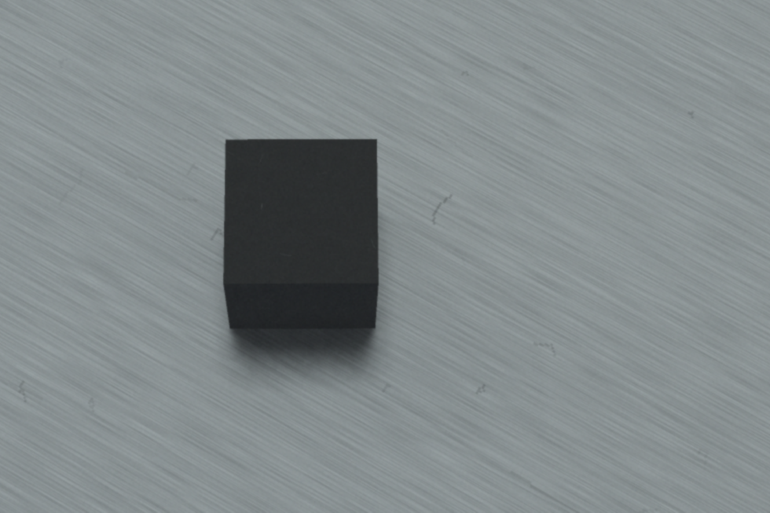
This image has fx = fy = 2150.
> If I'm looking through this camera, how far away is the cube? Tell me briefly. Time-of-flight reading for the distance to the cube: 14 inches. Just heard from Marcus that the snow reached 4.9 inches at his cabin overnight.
14 inches.
